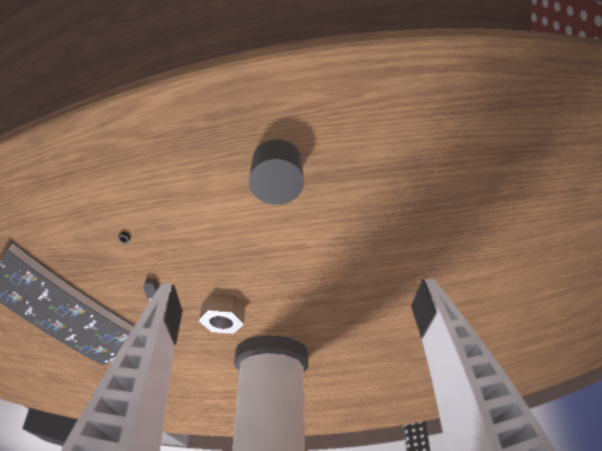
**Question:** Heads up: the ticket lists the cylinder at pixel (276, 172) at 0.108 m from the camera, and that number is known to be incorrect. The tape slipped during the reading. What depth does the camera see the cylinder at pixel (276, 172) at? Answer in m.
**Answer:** 0.204 m.

